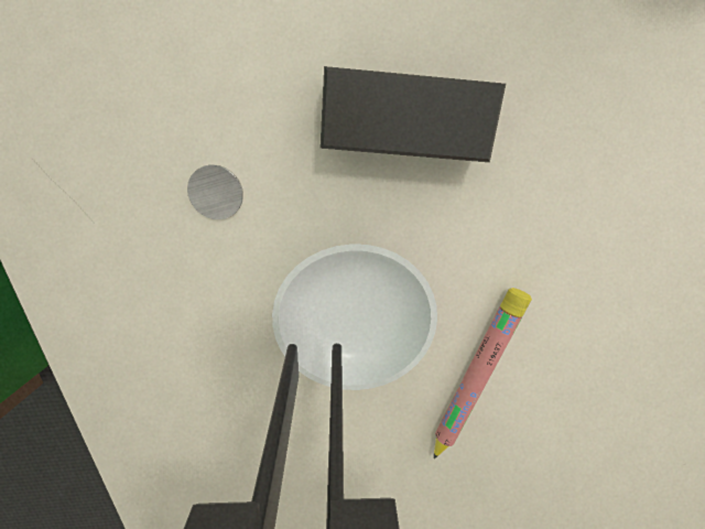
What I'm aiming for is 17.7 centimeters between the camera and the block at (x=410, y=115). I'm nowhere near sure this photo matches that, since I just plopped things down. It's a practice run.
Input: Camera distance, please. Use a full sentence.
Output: The z-distance from the camera to the block at (x=410, y=115) is 13.5 centimeters.
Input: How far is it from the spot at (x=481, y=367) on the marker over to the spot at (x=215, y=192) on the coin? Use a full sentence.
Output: A string stretched from the spot at (x=481, y=367) on the marker to the spot at (x=215, y=192) on the coin would measure 15.9 centimeters.
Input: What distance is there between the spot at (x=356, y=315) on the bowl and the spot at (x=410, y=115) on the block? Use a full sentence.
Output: From the spot at (x=356, y=315) on the bowl to the spot at (x=410, y=115) on the block it is 9.8 centimeters.
